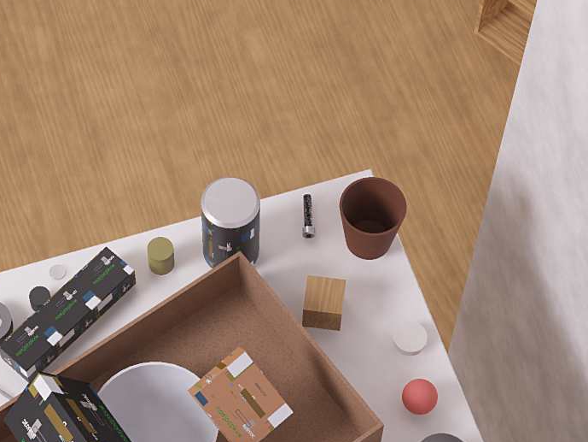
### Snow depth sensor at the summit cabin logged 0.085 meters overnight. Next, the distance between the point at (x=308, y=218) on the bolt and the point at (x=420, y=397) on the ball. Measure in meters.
0.27 meters

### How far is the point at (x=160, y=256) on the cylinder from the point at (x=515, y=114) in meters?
0.46 meters

